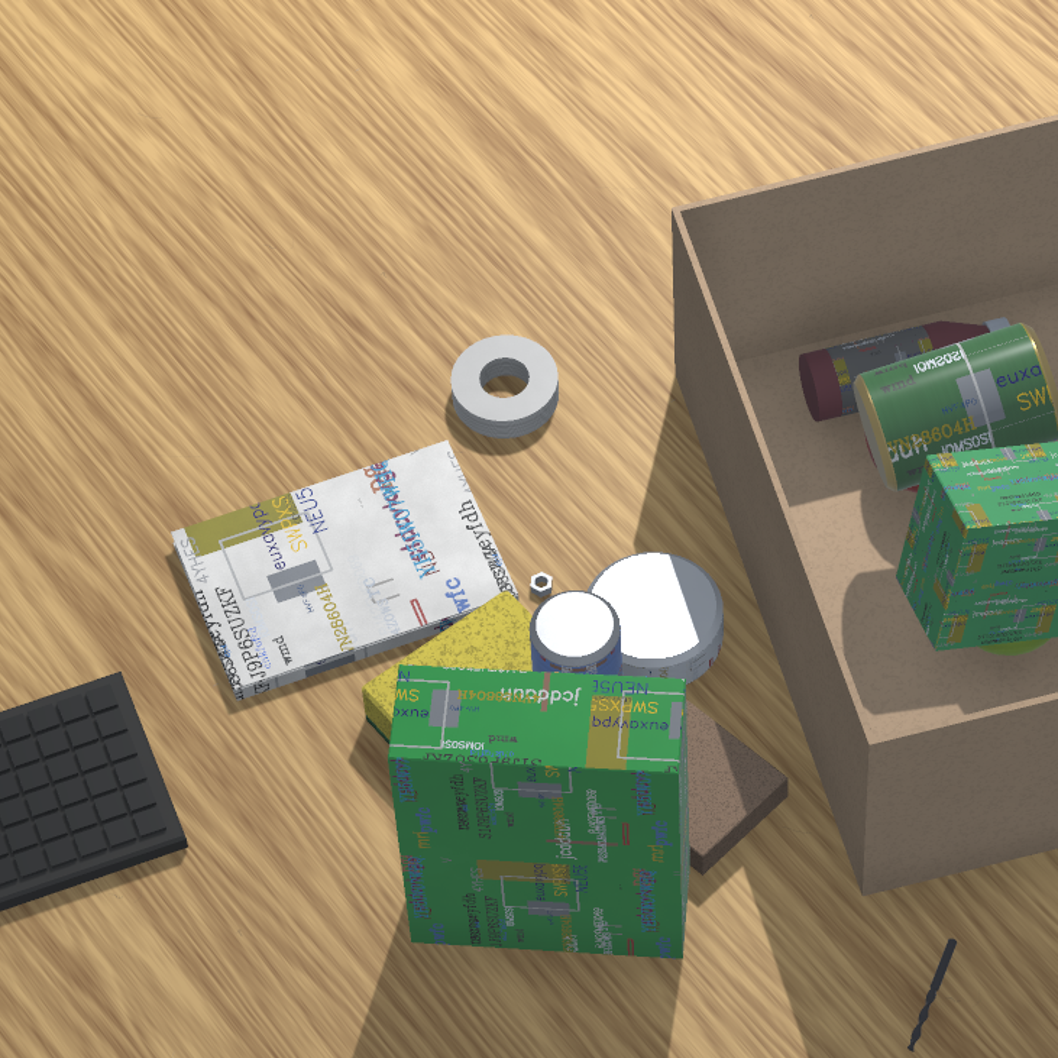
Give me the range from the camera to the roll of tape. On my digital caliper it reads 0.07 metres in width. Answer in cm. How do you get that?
Actual size: about 7.0 cm (your figure)
Edges: (452, 386), (557, 386)
Size in pixels = 557 - 452 = 105 px
Focal length: about 4390 px
Depth = focal length * actual size / size in pixels = 4390 * 7.0 / 105 = 292.7 cm
